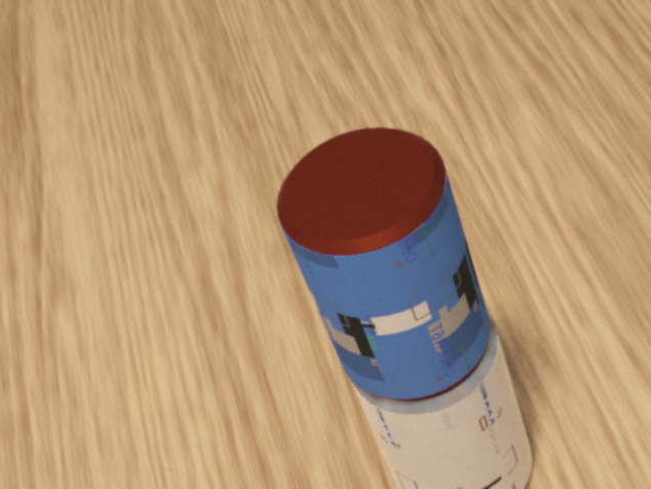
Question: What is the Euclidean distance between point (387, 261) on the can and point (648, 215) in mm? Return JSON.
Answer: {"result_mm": 306}

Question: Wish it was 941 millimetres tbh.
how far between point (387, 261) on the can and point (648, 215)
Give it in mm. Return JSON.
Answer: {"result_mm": 306}

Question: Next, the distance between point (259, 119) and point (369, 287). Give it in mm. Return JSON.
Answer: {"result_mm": 424}

